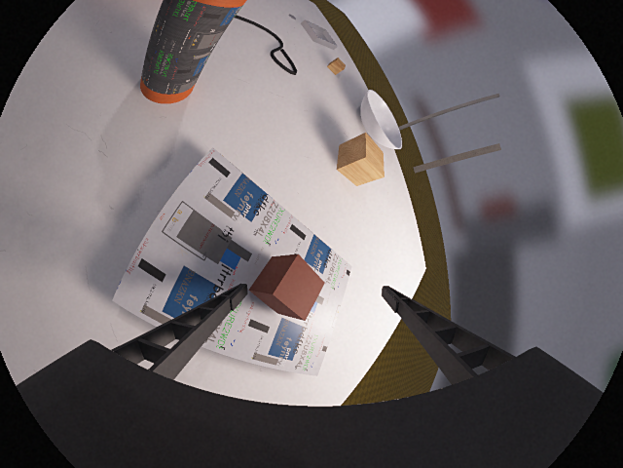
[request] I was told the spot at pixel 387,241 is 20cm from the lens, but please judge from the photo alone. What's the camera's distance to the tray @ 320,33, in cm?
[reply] 38.6
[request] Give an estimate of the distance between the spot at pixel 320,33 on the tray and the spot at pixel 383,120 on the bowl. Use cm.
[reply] 31.9
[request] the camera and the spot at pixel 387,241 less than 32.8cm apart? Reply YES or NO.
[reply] NO
